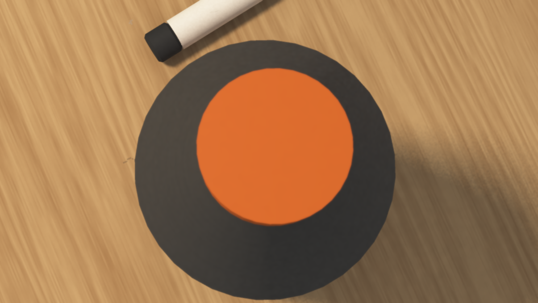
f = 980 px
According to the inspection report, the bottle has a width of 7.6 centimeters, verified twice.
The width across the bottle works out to 7.6 centimeters.
